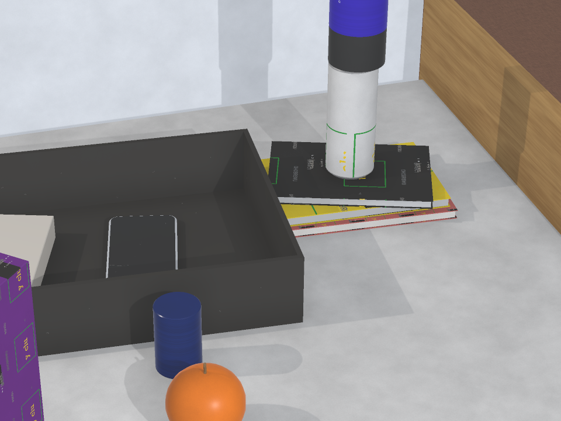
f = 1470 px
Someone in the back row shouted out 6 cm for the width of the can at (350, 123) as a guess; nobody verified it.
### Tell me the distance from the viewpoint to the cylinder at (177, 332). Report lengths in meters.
approx. 1.31 metres

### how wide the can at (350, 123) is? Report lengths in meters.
approx. 0.05 metres

